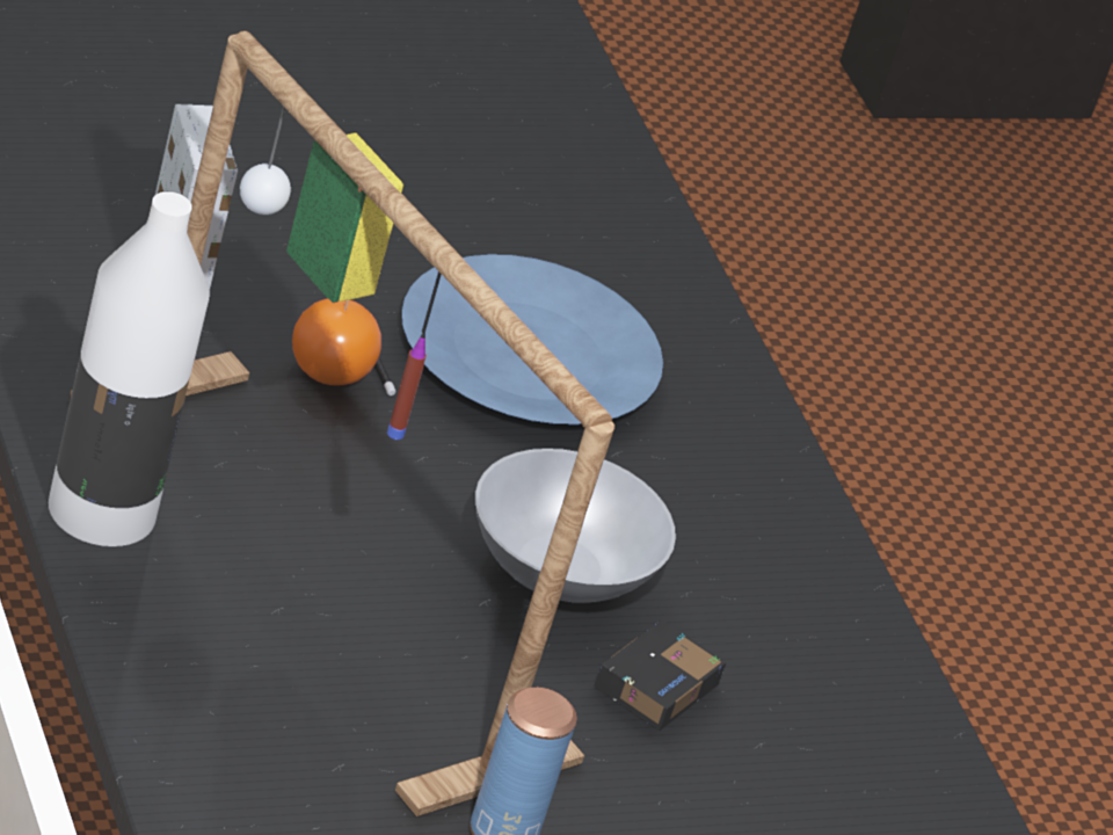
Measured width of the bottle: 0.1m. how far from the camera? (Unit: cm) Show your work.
Actual size ≈ 10.0 cm (as stated)
Endpoints: (81, 356), (188, 380)
Size in pixels = √((188 - 81)² + (380 - 356)²) = 110 px
Focal length ≈ 4380 px
Distance from the camera = focal length · actual size / size in pixels = 4380 · 10.0 / 110 = 398.2 cm
